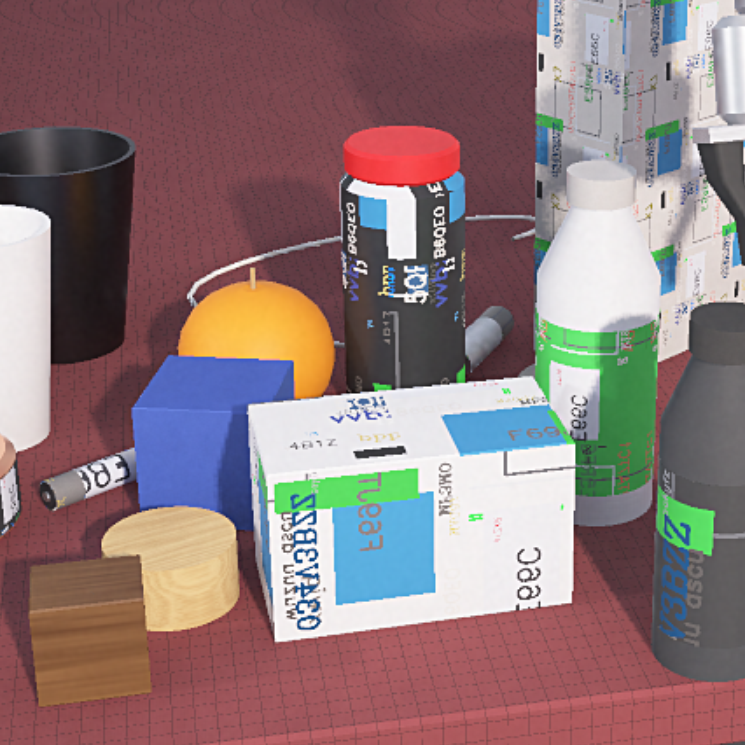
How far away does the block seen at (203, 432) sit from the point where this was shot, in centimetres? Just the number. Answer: 76.3
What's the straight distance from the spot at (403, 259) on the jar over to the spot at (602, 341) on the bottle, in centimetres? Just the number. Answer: 13.3
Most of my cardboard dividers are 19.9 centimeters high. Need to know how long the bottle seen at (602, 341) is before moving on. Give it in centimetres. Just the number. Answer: 16.3
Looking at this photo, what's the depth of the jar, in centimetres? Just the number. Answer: 84.4
